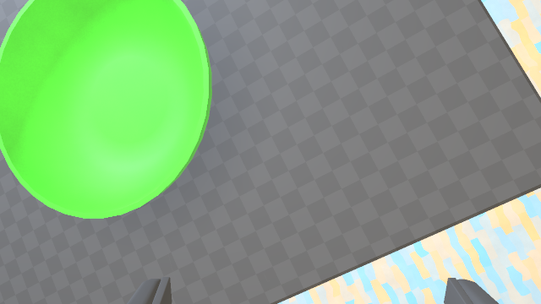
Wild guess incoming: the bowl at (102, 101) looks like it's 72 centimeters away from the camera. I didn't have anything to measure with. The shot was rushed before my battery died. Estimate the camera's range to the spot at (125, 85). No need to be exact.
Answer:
27 centimeters
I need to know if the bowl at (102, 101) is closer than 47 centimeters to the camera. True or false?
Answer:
true
